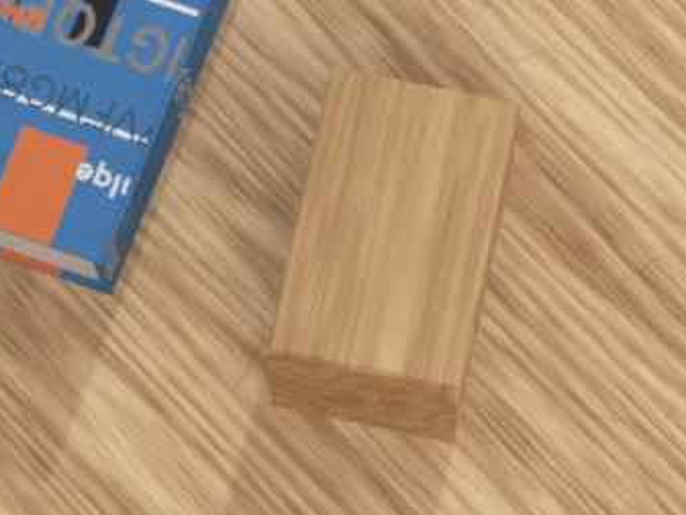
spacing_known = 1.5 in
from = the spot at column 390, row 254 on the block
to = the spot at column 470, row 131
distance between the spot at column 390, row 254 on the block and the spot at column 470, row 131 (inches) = 1.5
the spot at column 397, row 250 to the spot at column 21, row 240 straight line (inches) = 4.3
